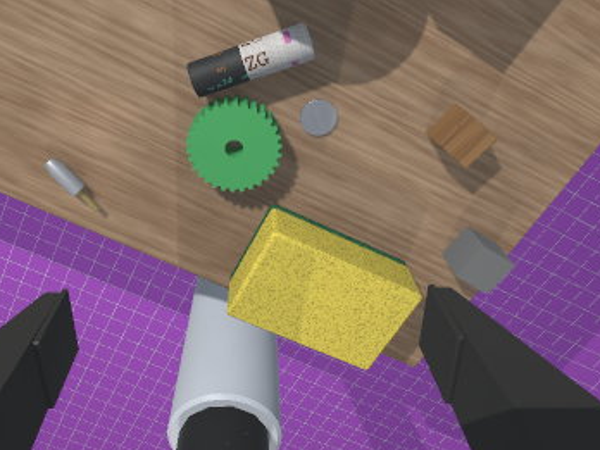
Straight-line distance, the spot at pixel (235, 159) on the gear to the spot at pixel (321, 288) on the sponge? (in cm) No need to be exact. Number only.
10
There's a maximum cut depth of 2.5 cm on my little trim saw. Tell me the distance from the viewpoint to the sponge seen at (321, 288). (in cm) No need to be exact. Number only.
31
